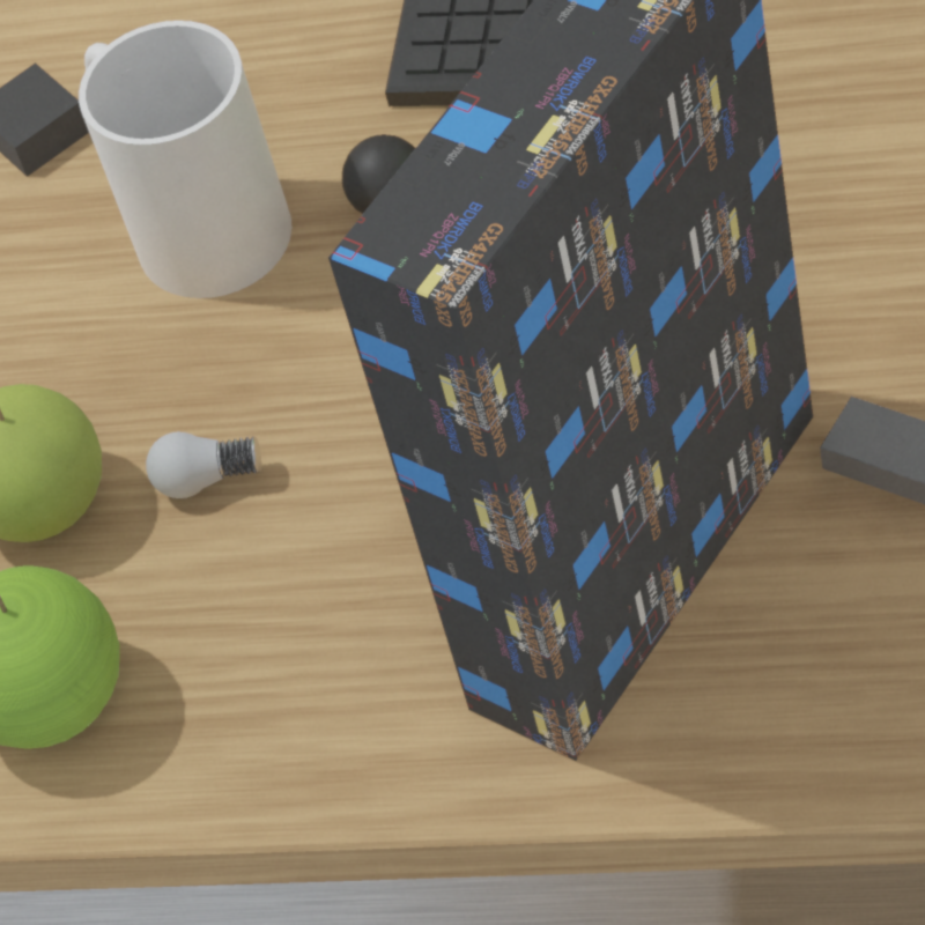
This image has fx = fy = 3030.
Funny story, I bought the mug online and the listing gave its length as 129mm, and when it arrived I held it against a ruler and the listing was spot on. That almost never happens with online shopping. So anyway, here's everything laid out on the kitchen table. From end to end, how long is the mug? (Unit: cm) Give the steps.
Real size = 12.9 cm, as given
Answer: 12.9 cm
